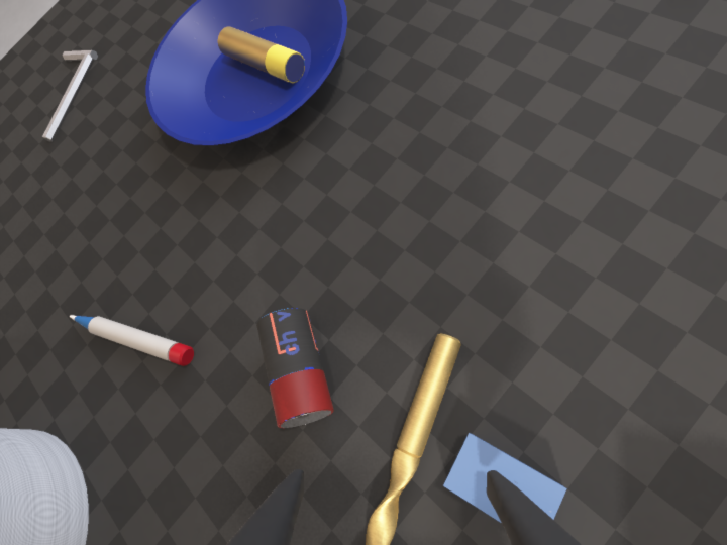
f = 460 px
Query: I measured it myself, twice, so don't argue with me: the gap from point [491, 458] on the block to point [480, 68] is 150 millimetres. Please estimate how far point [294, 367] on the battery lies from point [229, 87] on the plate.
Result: Straight line: 151 millimetres.
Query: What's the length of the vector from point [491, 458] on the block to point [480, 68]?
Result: It comes to 150 millimetres.
